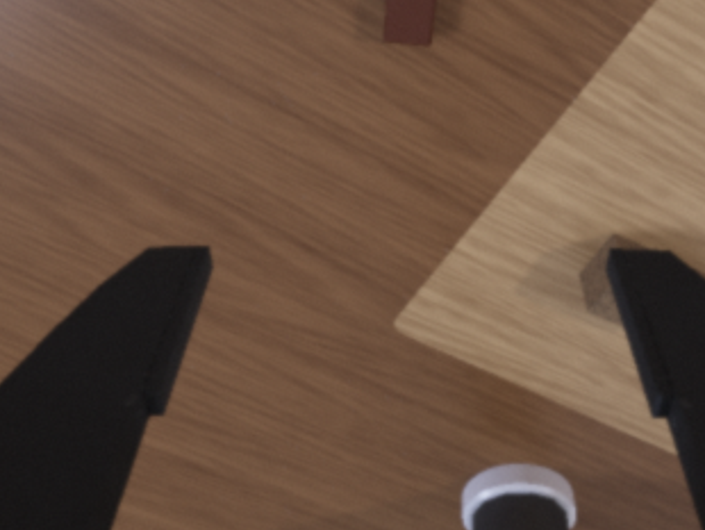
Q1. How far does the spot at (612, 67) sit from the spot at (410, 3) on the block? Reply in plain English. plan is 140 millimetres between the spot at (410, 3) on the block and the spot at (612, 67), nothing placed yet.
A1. A string stretched from the spot at (410, 3) on the block to the spot at (612, 67) would measure 116 millimetres.

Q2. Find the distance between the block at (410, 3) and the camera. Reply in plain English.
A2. The distance from the camera to the block at (410, 3) is 366 millimetres.

